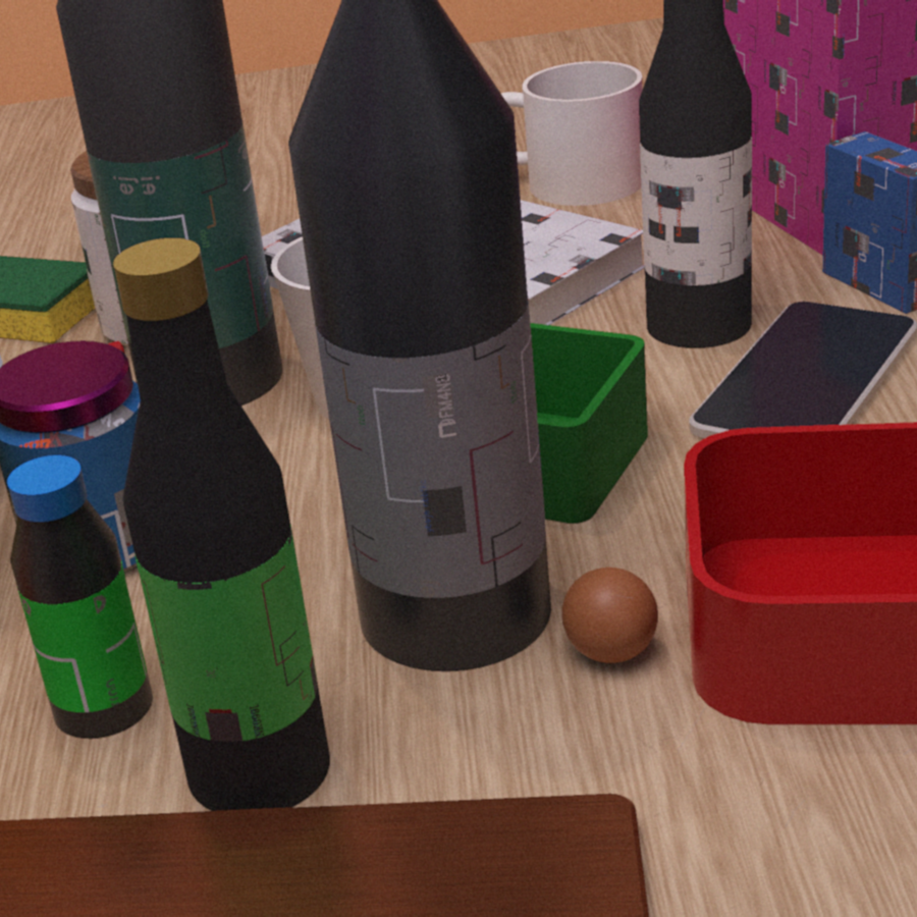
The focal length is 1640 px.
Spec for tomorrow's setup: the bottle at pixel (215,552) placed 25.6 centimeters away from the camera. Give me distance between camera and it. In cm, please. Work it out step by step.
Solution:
Actual size ≈ 5.8 cm
Edge pixels: (131, 539), (288, 512)
Apparent size = √((288 - 131)² + (539 - 512)²) = 159 px
Distance from the camera = focal length · actual size / apparent size = 1640 · 5.8 / 159 = 59.8 cm
